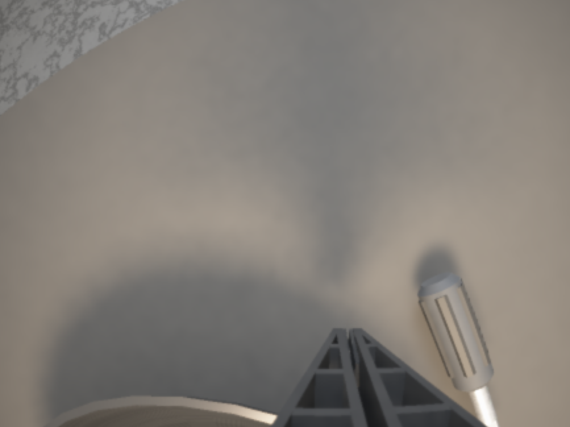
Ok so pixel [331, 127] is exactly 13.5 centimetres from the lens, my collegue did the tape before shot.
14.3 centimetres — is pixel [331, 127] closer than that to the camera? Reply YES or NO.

YES

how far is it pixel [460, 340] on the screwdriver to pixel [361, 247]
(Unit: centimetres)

4.8 centimetres

